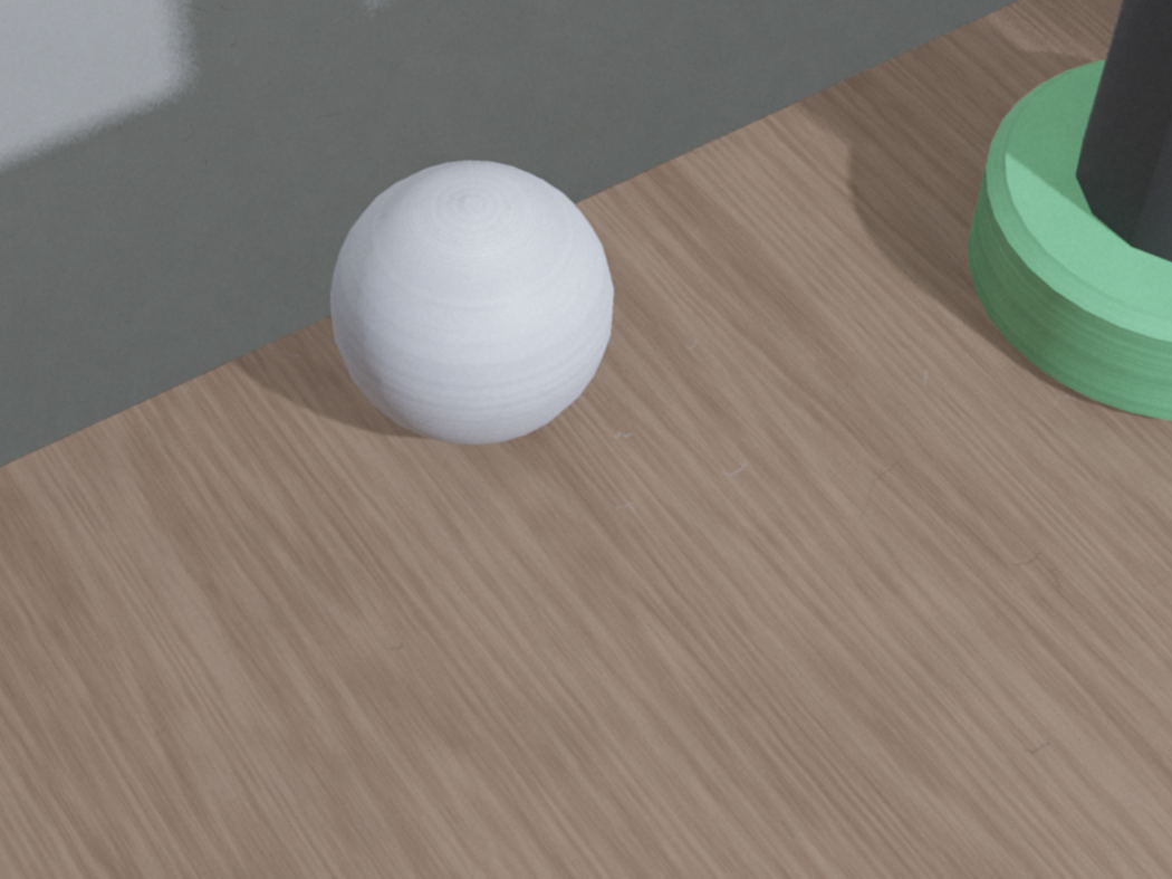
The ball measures 6.5 cm across.
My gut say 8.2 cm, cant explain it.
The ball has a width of 6.5 cm.
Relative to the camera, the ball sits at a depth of 52.5 cm.
